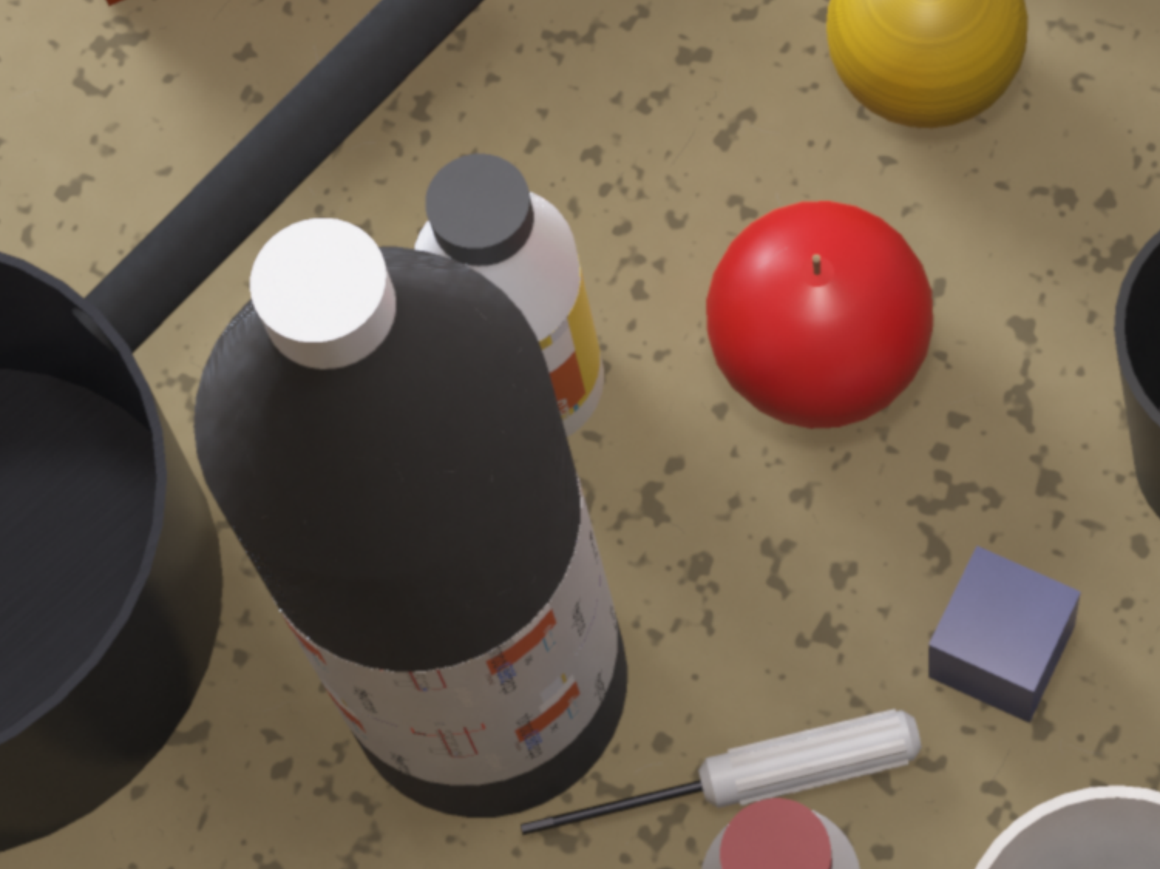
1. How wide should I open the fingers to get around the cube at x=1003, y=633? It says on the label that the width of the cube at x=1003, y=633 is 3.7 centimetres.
3.7 centimetres.
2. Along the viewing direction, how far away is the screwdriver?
94.9 centimetres.
